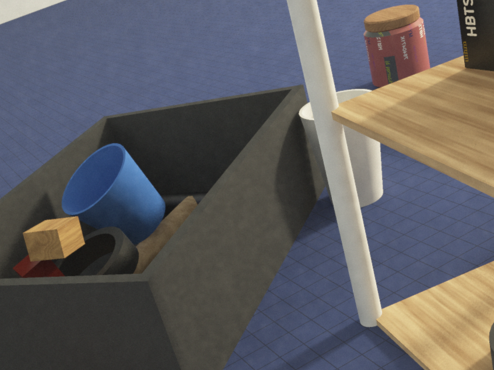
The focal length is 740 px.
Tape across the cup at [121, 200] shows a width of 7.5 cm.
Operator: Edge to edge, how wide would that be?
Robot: 7.5 cm wide.
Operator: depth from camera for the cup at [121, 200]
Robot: That's 72.9 cm.
